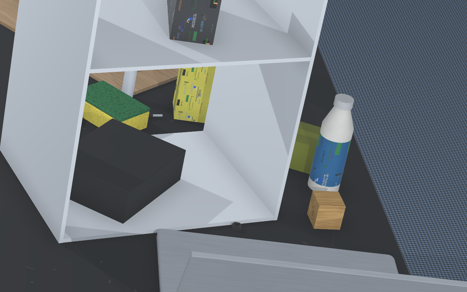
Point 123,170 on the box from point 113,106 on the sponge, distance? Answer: 0.24 m
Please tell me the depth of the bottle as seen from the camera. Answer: 2.57 m
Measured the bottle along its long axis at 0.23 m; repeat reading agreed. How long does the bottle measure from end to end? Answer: 0.23 m
